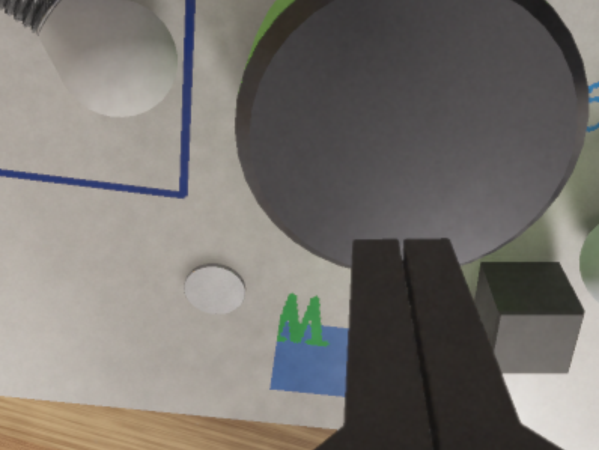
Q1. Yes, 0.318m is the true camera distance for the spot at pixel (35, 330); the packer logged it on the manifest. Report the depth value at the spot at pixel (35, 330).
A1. The stated value is 0.318m.

